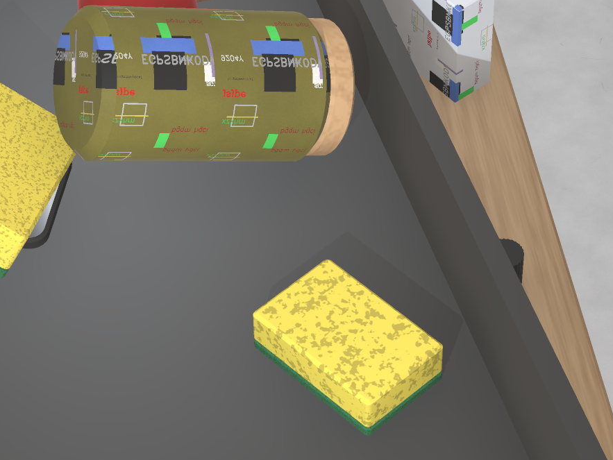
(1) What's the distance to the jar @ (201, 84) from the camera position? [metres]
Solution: 1.37 metres.
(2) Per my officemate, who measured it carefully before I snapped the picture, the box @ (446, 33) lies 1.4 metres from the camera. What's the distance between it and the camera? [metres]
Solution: 1.4 metres.
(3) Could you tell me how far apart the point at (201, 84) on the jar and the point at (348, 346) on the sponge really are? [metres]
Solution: 0.15 metres.
